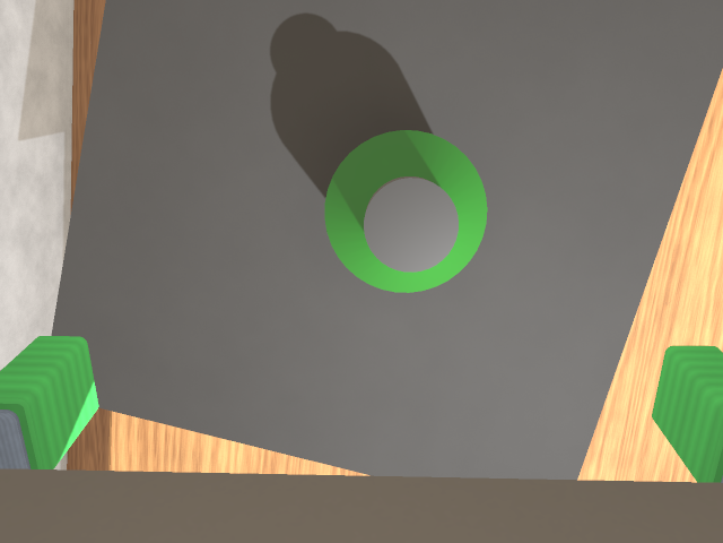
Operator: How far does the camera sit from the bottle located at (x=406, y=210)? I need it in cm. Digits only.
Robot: 19.4
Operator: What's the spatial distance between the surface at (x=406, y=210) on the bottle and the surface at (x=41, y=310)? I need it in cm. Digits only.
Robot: 92.9
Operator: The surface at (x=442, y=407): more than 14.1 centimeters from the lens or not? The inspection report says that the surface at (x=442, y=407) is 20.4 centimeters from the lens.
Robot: Yes
